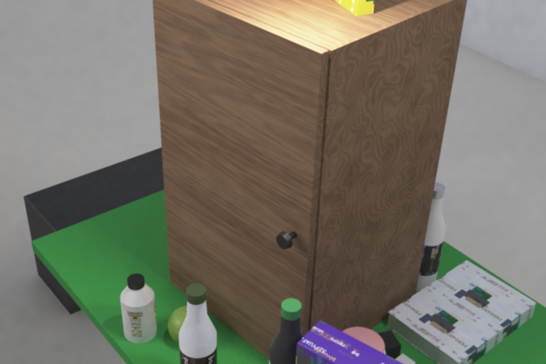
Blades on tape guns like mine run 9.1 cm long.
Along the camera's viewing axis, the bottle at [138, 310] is 133.9 cm out.
